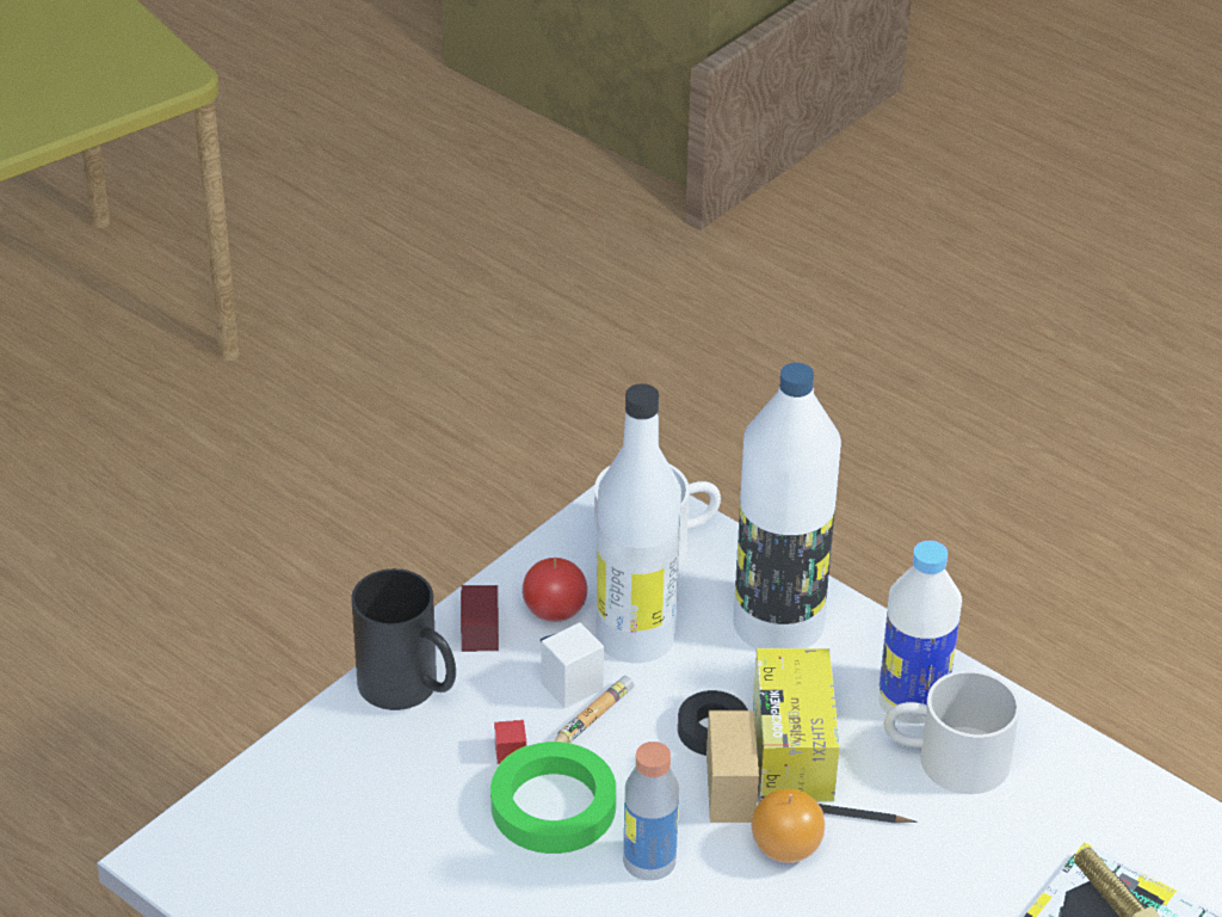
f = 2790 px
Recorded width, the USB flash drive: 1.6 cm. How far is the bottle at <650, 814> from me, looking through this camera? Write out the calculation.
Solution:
Physical span: about 4.6 cm
Edges: (624, 810), (678, 812)
Span in pixels = sqrt((678 - 624)^2 + (812 - 810)^2) = 54 px
Depth = focal length * physical span / span in pixels = 2790 * 4.6 / 54 = 237.7 cm
